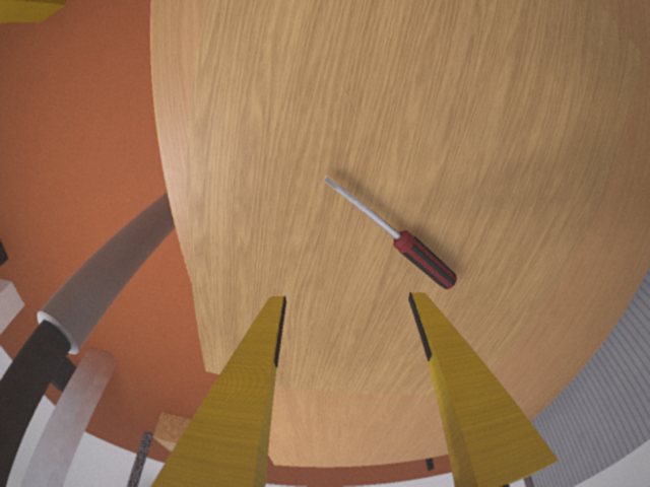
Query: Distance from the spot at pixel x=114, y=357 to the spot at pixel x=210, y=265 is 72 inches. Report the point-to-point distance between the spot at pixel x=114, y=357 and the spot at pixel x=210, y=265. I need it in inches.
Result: 72 inches
